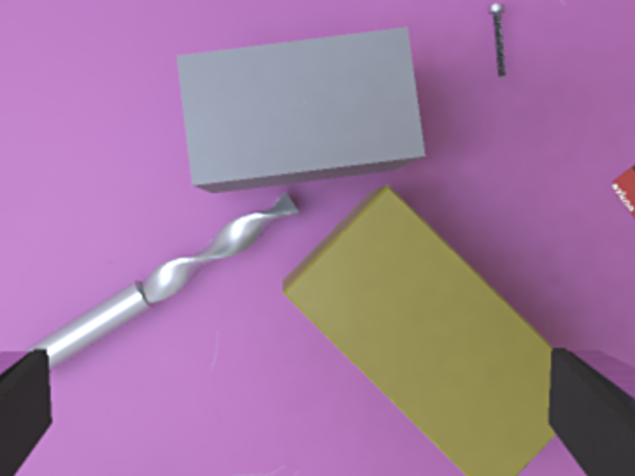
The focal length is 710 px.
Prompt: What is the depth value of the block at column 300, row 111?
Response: It's about 202 millimeters away.

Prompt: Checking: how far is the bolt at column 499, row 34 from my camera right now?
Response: It's roughly 257 millimeters from the lens.

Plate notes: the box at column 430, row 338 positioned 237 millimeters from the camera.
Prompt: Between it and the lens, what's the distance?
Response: The stated value is 237 millimeters.

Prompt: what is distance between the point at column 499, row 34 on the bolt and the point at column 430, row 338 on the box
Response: It comes to 125 millimeters.

